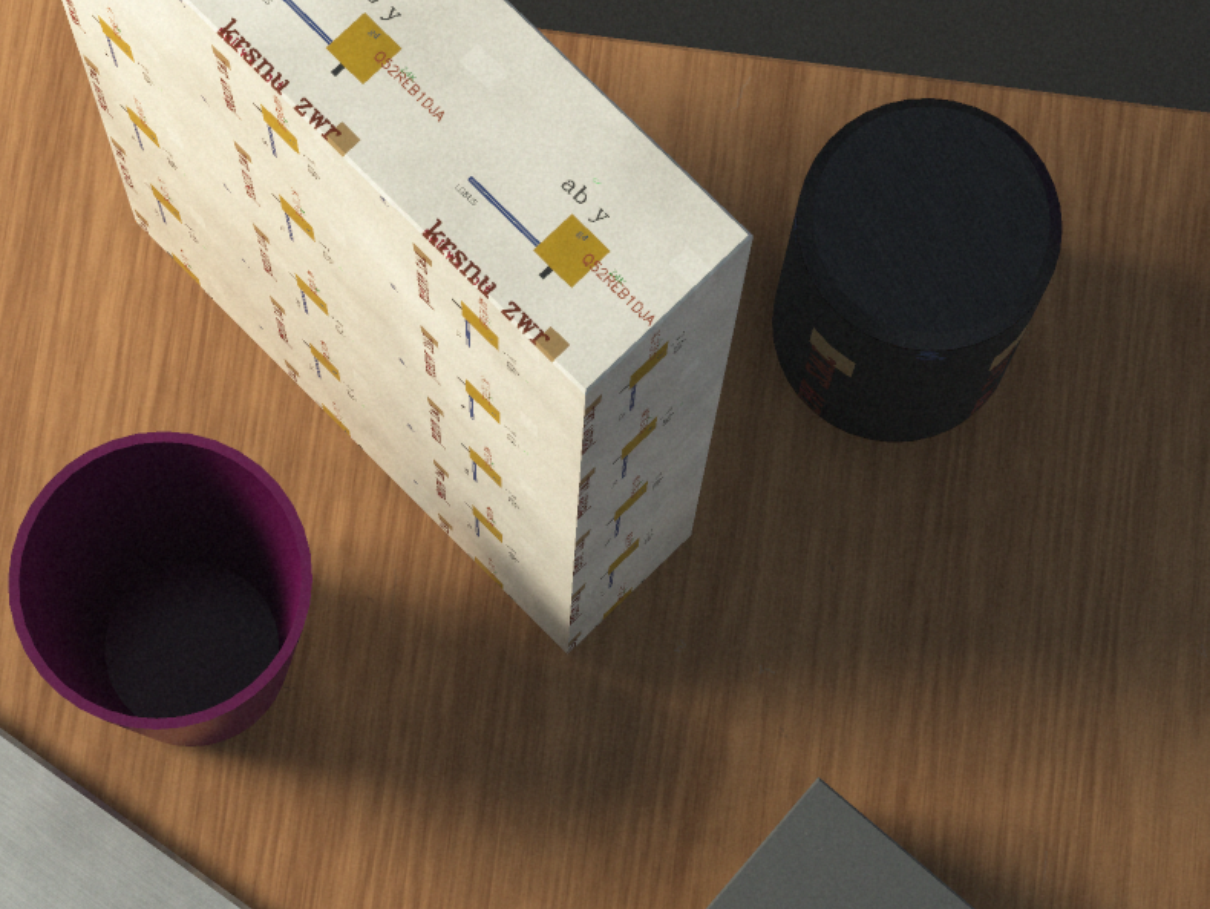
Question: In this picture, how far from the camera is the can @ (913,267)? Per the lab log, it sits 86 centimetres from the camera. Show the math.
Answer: Depth ≈ 86.0 cm (your figure)
So the depth is 86.0 cm.
